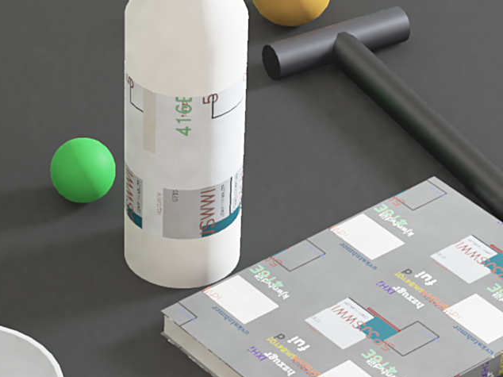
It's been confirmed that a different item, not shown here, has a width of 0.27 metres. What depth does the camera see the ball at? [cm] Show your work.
Actual size: about 4.3 cm
Opposite edges: (51, 170), (114, 170)
Size in the image = 114 - 51 = 63 px
Focal length: about 2600 px
Depth = focal length * actual size / size in the image = 2600 * 4.3 / 63 = 177.5 cm
